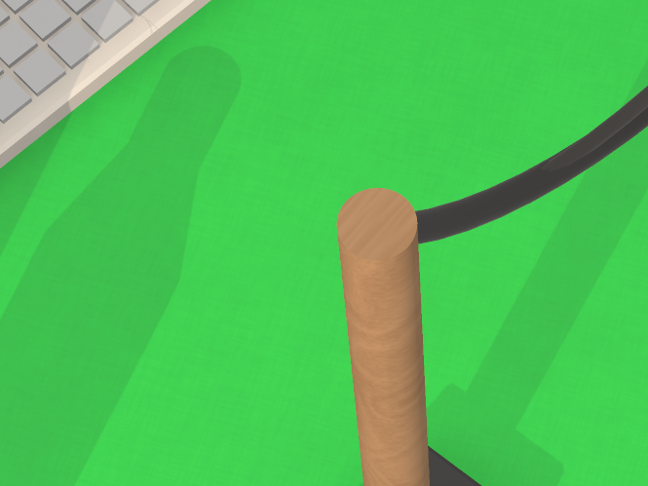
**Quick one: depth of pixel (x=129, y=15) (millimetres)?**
Approximately 1253 millimeters.

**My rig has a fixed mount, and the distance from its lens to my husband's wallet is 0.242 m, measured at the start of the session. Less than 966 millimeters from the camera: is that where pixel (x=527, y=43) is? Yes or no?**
No.

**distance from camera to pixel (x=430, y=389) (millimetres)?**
Approximately 1189 millimeters.

